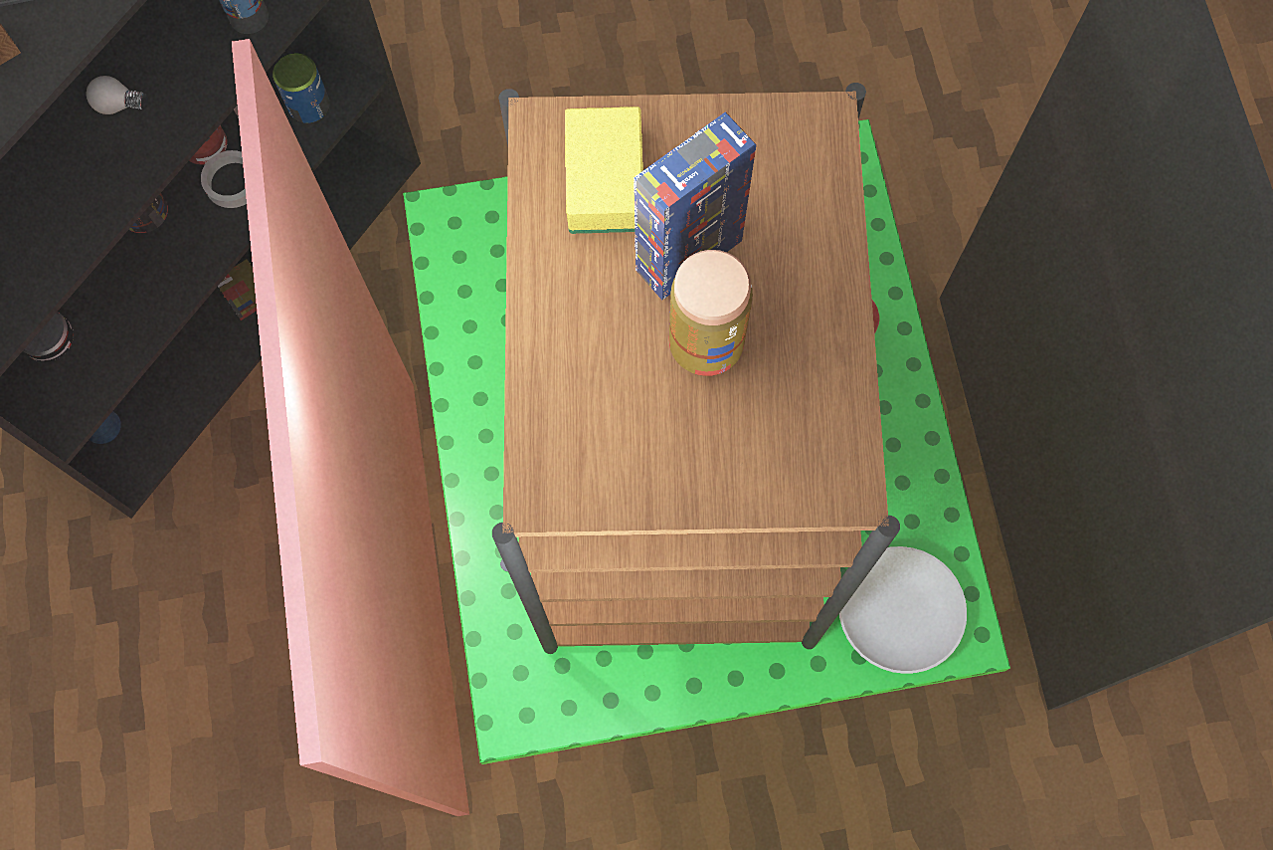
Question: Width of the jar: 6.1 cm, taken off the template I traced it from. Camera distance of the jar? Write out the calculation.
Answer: Real size ≈ 6.1 cm (as stated)
Edges: (670, 307), (748, 318)
Size in the image = sqrt((748 - 670)^2 + (318 - 307)^2) = 79 px
Focal length ≈ 1380 px
Depth = focal length * real size / size in the image = 1380 * 6.1 / 79 = 106.6 cm
